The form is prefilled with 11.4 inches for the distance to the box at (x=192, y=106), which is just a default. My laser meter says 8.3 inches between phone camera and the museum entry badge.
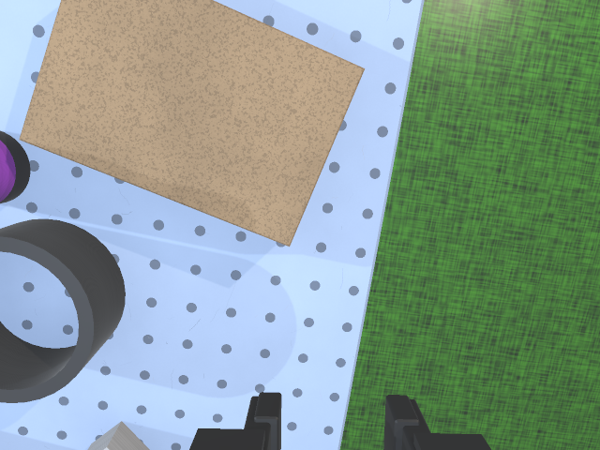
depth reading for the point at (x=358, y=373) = 38.7 inches.
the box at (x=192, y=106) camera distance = 8.9 inches.
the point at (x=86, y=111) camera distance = 8.9 inches.
